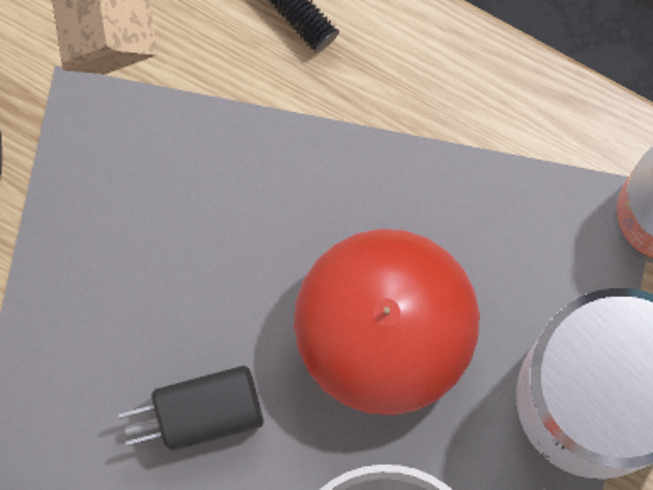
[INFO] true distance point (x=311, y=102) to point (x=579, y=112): 0.124 m
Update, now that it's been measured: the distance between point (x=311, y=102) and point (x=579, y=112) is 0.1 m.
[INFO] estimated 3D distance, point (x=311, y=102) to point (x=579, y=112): 0.1 m
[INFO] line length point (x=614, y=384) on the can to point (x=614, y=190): 0.119 m
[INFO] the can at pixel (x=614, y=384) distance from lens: 0.789 m
